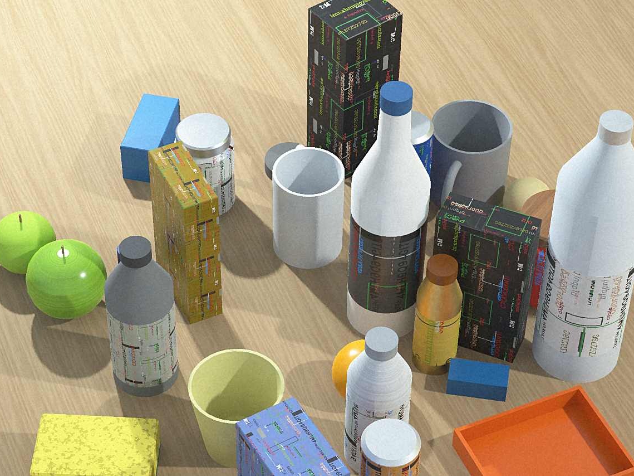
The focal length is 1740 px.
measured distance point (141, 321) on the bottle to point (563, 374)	0.43 m
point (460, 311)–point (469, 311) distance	0.03 m
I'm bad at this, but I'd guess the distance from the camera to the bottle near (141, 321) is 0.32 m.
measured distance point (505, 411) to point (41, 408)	0.45 m
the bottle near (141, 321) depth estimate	1.65 m
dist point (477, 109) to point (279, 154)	0.23 m
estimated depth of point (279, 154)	1.95 m
